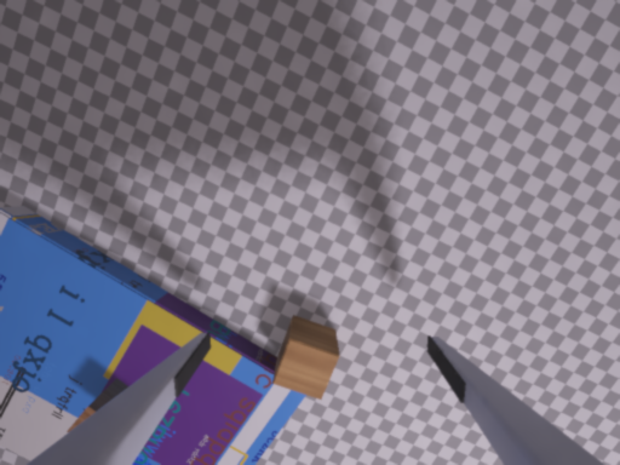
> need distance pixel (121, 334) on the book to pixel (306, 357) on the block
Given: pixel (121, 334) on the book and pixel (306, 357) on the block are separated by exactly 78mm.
78mm
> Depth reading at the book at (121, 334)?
Around 114mm
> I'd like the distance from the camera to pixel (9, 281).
Around 111mm
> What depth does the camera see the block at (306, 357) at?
Around 104mm
